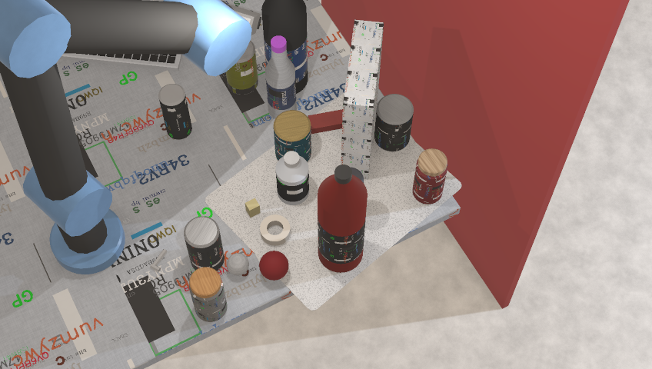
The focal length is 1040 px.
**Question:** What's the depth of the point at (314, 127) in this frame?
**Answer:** 2.16 m.

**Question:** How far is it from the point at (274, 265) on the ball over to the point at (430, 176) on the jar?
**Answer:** 0.34 m.

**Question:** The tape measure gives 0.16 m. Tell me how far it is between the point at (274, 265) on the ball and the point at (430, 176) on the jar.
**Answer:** 0.16 m.

